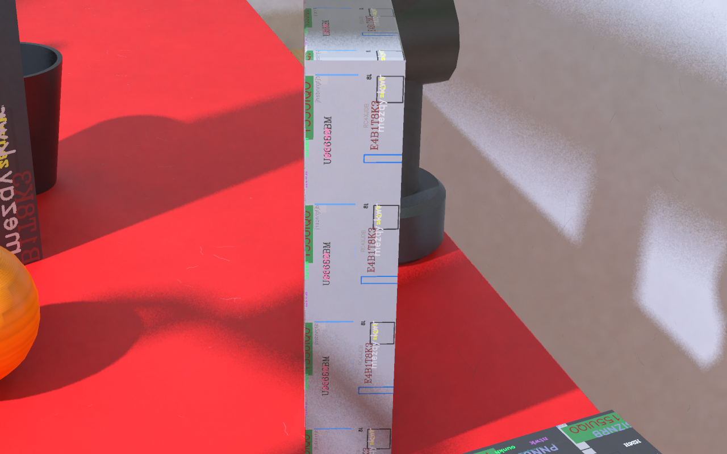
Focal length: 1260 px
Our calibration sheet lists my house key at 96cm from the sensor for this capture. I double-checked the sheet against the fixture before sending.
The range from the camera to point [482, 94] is 155.1cm.
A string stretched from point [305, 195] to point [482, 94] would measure 109.4cm.
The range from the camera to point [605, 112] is 126.3cm.
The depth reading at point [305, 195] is 48.1cm.
